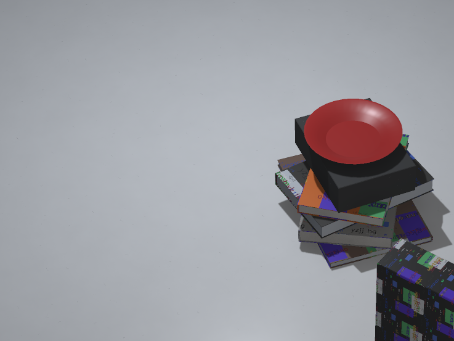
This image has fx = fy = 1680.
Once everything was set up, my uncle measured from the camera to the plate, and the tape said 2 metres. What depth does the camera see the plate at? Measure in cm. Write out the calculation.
Depth = 200.0 cm (from the question)
There's nothing to calculate: the depth is 200.0 cm.
